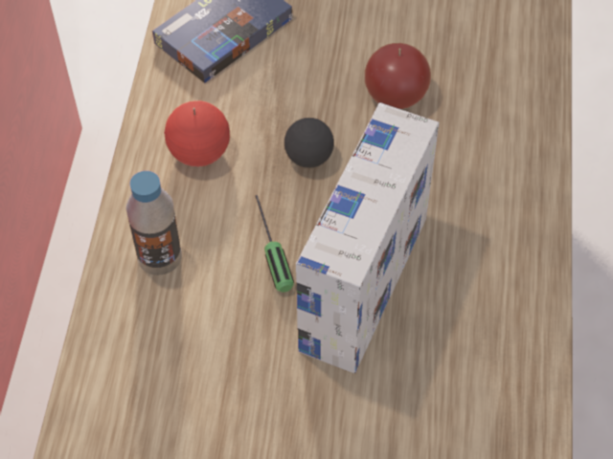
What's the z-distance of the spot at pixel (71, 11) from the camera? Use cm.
~266.1 cm
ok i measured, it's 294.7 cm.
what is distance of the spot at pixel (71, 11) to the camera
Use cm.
294.7 cm
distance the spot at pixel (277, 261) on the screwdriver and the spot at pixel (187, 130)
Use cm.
~19.8 cm
